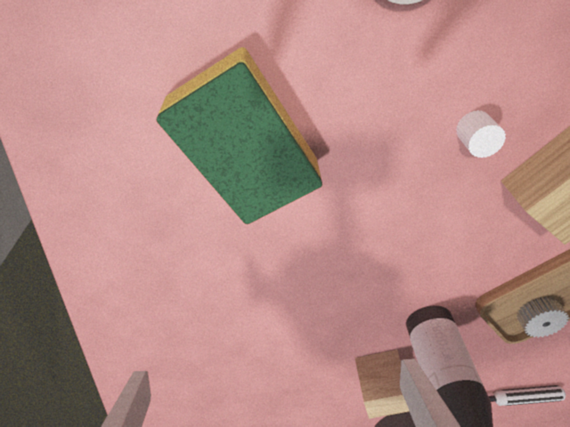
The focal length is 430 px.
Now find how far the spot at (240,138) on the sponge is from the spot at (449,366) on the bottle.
About 247 mm apart.

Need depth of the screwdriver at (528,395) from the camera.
It's about 477 mm away.

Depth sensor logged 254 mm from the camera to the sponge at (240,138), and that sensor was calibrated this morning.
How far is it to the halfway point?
It works out to 127 mm.

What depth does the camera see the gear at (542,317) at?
The camera is 393 mm from the gear at (542,317).

